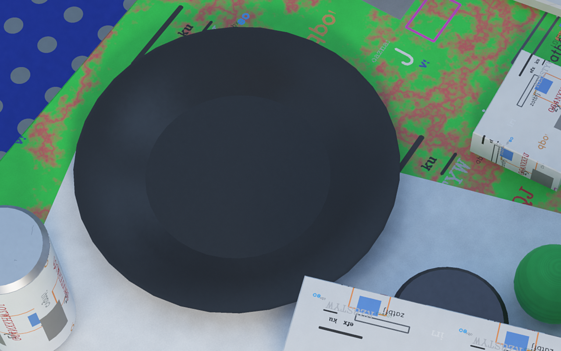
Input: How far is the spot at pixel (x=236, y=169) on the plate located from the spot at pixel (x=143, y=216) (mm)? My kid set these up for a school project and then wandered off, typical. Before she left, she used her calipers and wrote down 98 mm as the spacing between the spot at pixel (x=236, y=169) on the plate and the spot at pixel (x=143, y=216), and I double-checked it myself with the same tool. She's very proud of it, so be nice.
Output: 98 mm
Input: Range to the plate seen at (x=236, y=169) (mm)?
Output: 1349 mm
